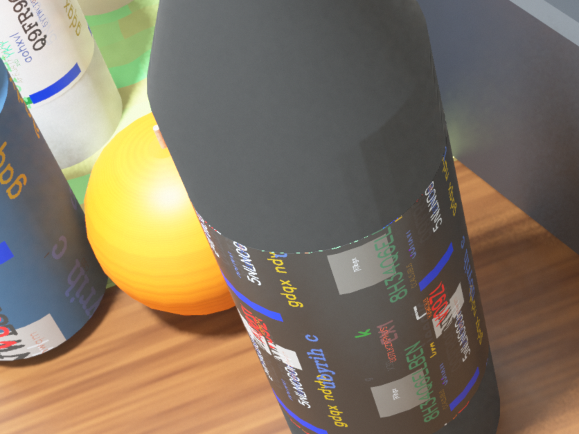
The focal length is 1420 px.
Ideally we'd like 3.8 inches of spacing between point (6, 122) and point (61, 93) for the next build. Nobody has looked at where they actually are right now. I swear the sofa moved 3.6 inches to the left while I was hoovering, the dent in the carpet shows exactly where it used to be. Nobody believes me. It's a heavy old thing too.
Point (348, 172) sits 14.1 inches from the camera.
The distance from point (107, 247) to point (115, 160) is 1.3 inches.
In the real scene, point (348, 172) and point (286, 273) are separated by 1.7 inches, point to point.
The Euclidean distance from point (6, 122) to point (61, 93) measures 4.3 inches.
